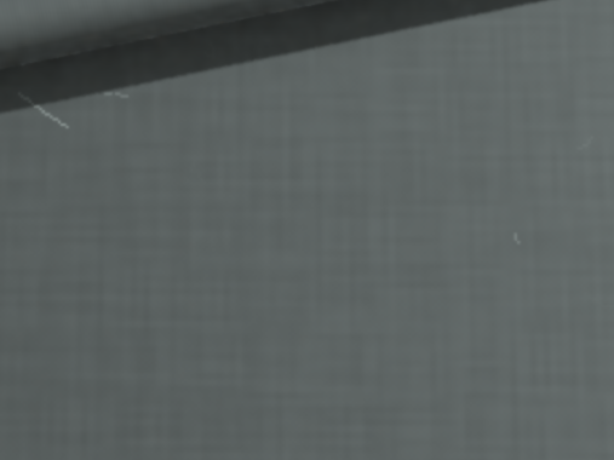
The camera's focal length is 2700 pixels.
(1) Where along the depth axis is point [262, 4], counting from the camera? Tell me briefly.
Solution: 13.4 in, roughly.
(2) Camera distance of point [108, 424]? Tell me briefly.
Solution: That's 13.1 in.
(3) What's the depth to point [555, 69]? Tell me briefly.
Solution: Point [555, 69] sits about 13.6 in away.
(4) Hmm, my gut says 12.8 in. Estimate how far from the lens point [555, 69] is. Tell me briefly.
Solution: About 13.6 in from the camera.
